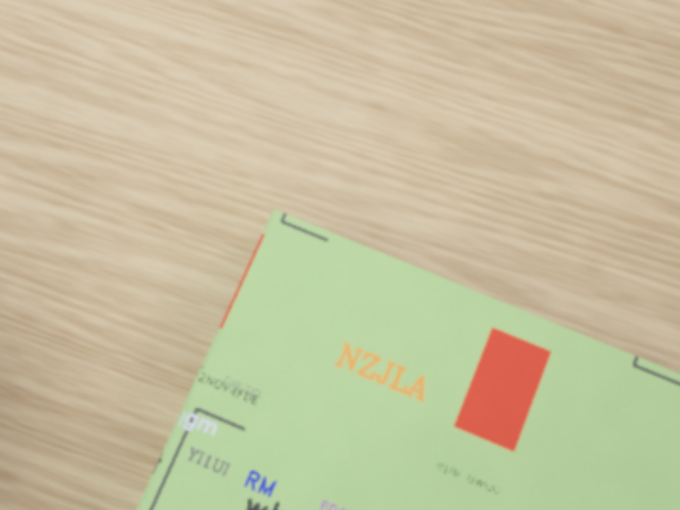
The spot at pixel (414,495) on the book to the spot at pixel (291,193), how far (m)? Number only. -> 0.089
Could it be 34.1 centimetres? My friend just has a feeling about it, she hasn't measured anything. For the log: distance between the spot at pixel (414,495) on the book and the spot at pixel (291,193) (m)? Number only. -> 0.089
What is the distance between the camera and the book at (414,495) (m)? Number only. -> 0.201
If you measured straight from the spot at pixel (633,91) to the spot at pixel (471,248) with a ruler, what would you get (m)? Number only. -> 0.067
